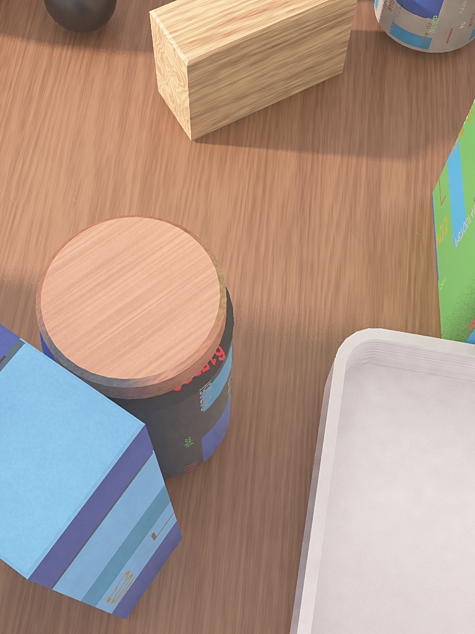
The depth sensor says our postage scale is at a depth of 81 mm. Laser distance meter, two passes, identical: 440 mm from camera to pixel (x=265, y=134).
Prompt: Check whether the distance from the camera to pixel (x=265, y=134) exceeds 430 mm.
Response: Yes

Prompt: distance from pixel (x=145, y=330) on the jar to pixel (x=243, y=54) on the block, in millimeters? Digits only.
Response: 204

